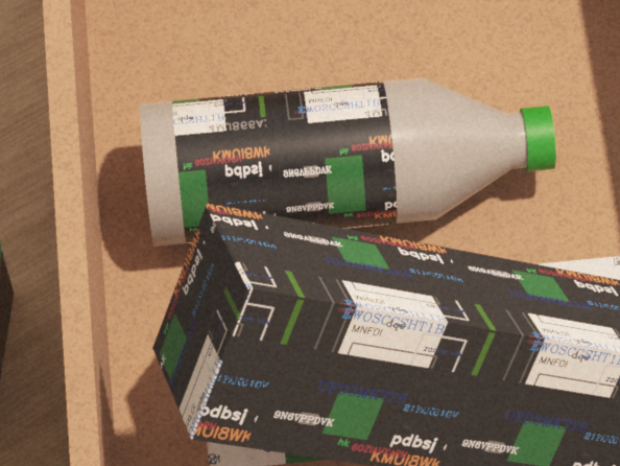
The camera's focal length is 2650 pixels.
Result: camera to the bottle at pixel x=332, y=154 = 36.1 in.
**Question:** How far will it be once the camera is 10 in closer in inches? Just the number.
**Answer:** 26.1

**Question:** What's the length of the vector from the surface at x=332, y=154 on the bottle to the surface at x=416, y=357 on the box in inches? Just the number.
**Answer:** 6.2

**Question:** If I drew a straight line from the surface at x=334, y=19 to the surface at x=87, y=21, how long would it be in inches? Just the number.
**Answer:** 3.7

